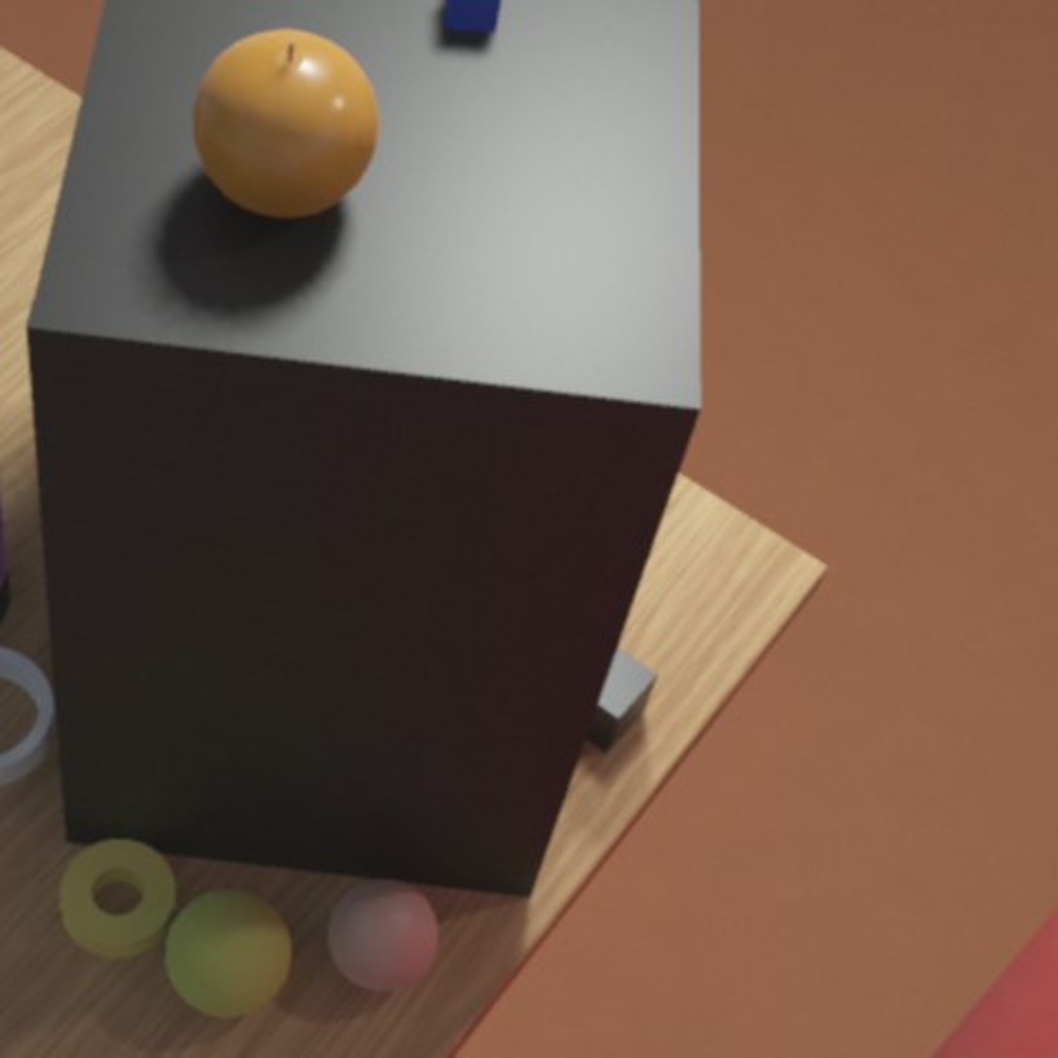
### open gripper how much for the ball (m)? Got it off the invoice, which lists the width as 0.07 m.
0.07

